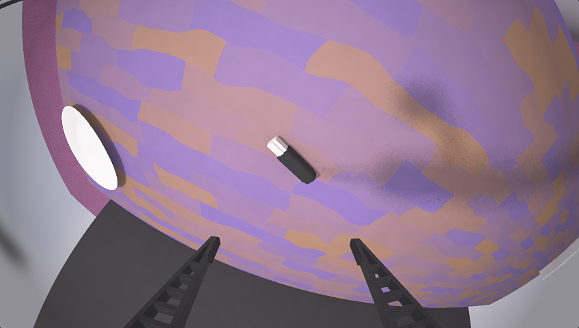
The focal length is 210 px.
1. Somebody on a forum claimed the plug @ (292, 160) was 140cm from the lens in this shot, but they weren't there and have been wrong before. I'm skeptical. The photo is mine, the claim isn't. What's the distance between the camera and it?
About 18.8cm from the camera.
